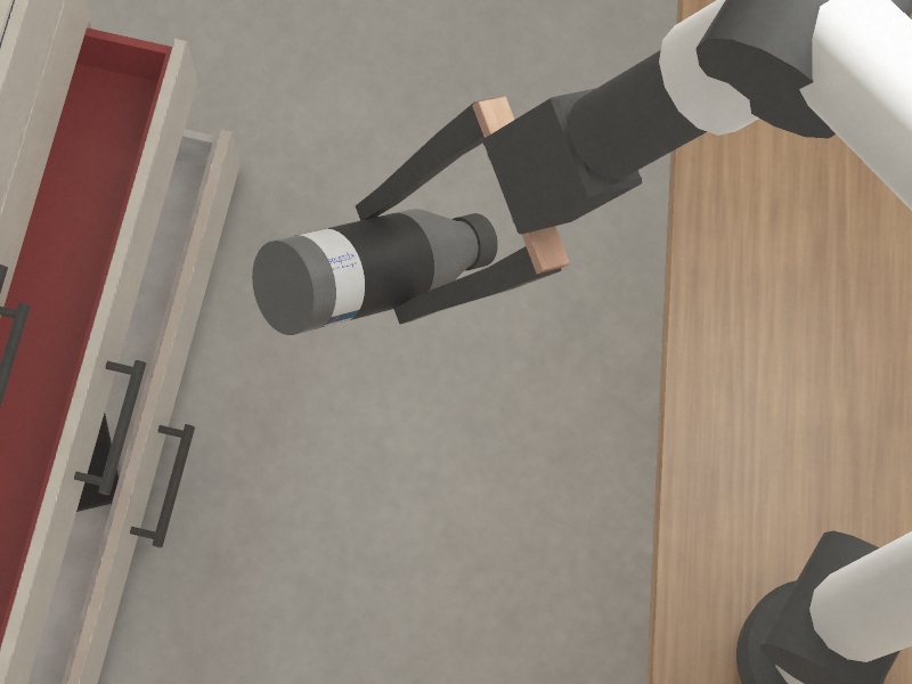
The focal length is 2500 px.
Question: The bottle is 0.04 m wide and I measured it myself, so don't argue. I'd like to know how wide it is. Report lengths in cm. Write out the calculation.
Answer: Real size ≈ 4.0 cm (your figure)
Answer: 4.0 cm
